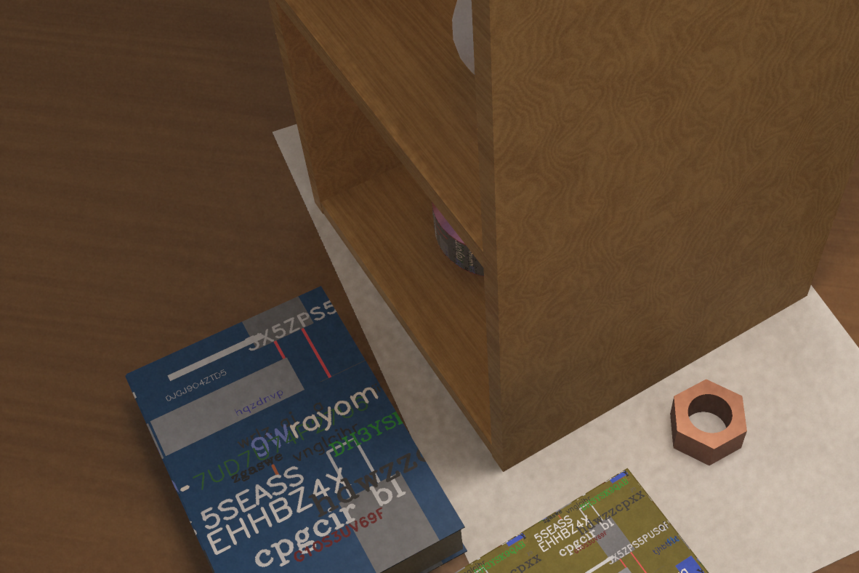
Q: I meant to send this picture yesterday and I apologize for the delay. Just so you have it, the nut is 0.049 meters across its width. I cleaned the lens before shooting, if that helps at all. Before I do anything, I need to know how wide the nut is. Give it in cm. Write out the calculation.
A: Physical span ~ 4.9 cm (your figure)
Answer: 4.9 cm
